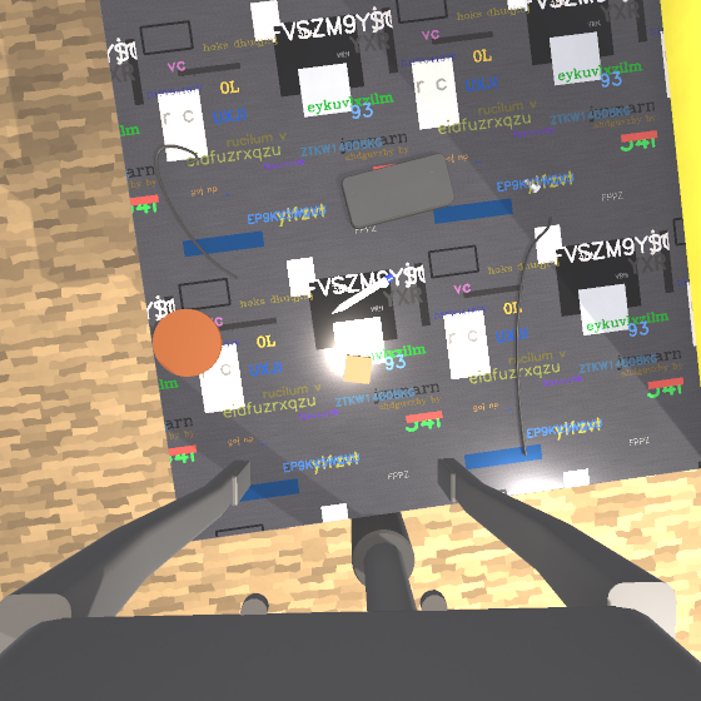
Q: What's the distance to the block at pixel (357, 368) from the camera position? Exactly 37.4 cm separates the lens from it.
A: Depth: 37.4 cm.
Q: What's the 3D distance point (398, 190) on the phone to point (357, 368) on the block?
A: 25.8 cm
